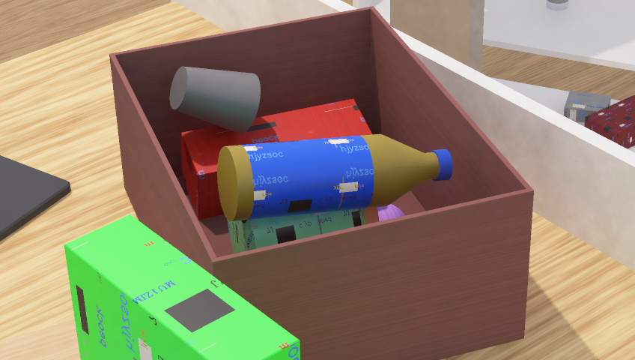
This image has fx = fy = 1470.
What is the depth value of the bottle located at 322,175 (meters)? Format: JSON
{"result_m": 1.35}
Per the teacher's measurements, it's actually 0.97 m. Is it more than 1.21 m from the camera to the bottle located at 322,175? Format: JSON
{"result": false}
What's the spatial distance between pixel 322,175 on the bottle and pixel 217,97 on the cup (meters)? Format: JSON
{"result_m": 0.17}
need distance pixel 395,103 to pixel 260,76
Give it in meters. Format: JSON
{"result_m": 0.11}
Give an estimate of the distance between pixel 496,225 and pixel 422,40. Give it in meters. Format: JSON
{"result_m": 0.9}
